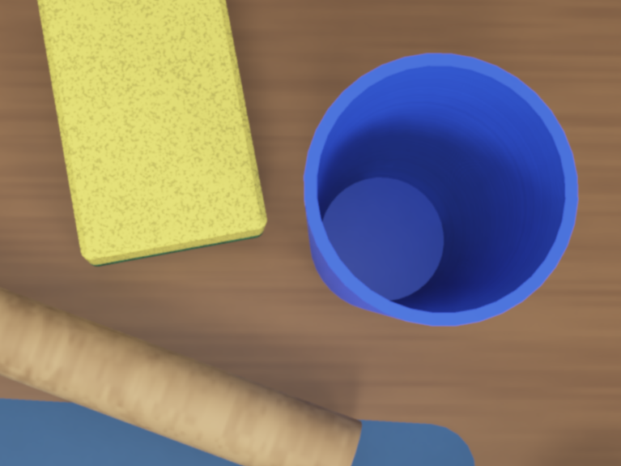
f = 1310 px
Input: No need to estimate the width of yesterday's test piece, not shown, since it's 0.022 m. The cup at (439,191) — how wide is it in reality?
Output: Approximately 0.064 m
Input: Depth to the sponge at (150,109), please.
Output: Approximately 0.396 m
